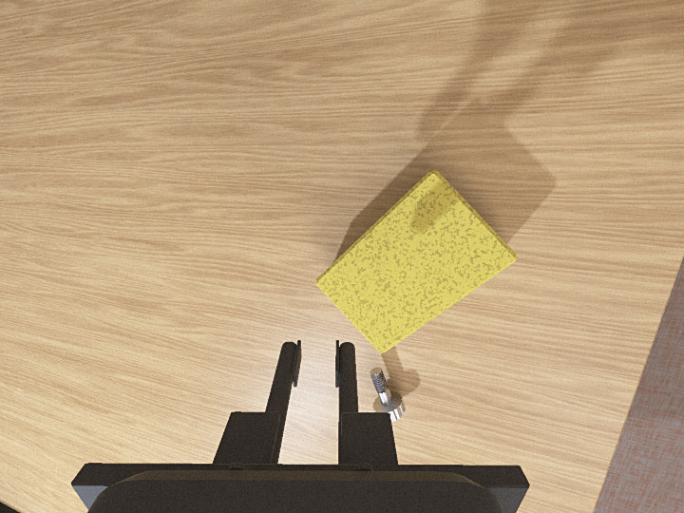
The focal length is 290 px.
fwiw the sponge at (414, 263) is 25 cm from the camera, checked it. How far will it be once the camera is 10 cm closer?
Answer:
15 cm
